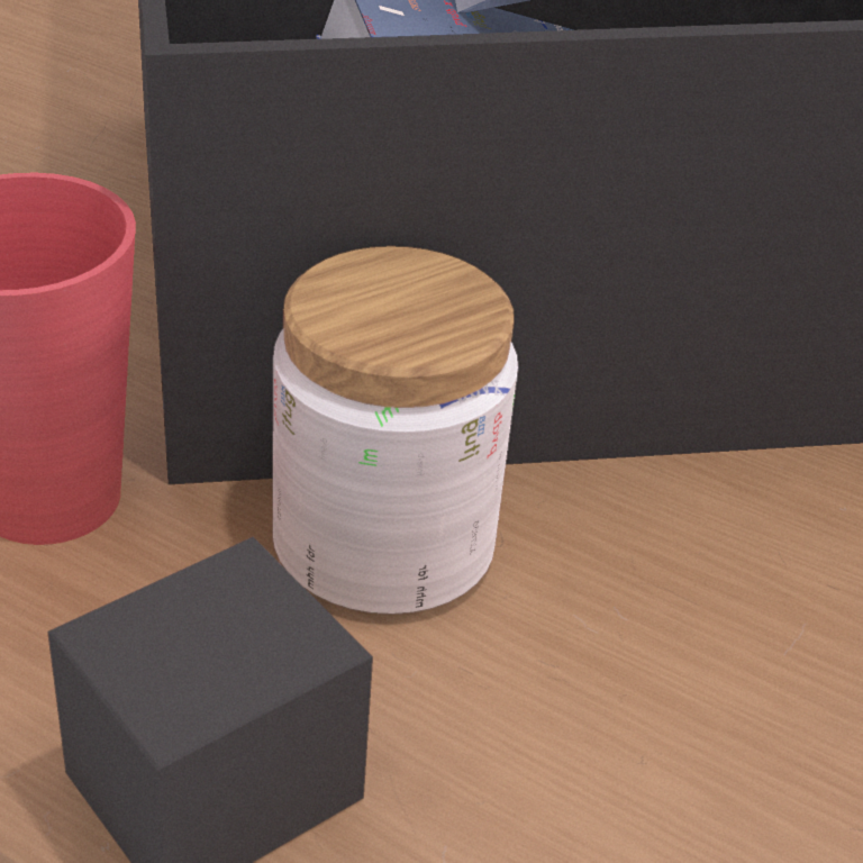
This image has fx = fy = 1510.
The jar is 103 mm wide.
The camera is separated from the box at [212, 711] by 537 mm.
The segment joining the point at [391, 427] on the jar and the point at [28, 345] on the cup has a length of 159 mm.
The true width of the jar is 103 mm.
